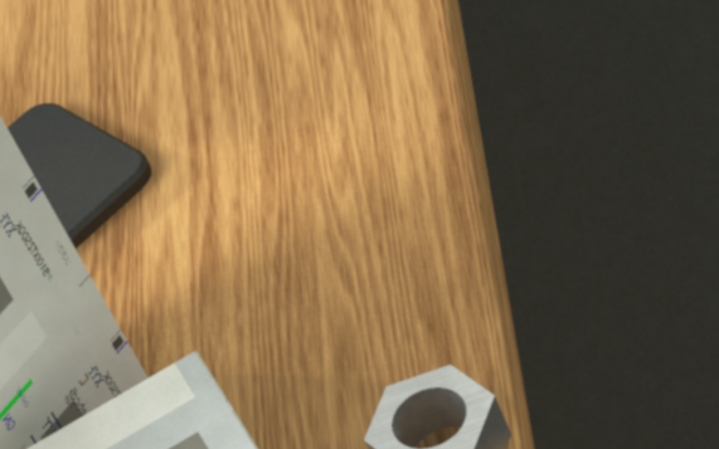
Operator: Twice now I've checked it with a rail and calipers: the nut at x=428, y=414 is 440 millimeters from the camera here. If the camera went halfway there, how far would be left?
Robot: 220 millimeters.
